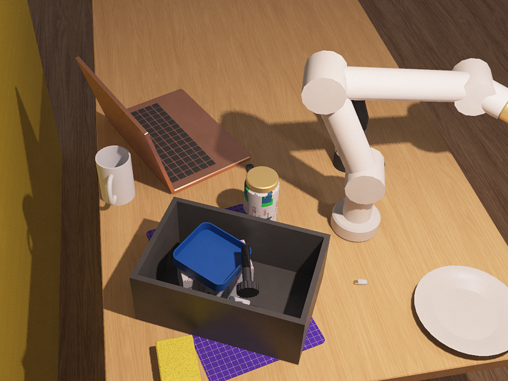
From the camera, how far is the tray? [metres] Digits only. 1.157
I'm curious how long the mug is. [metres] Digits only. 0.123
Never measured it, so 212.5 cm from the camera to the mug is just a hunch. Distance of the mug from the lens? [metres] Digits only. 1.306
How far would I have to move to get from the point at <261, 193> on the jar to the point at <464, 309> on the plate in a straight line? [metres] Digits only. 0.433
